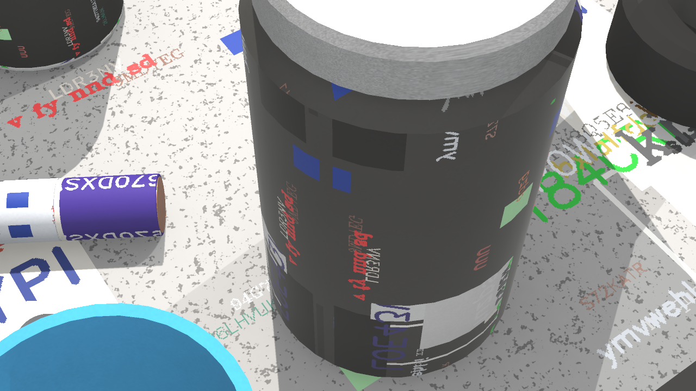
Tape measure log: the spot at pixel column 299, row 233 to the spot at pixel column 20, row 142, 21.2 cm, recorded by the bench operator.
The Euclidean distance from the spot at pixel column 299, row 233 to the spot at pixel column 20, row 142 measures 21.2 cm.
